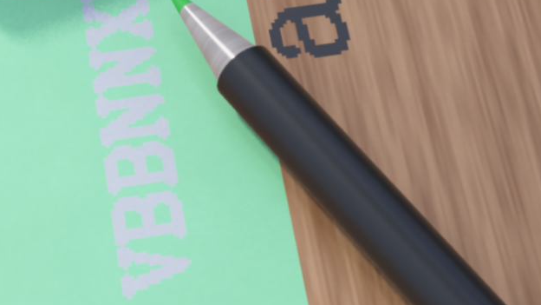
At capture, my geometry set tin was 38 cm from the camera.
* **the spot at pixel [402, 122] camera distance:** 29.5 cm
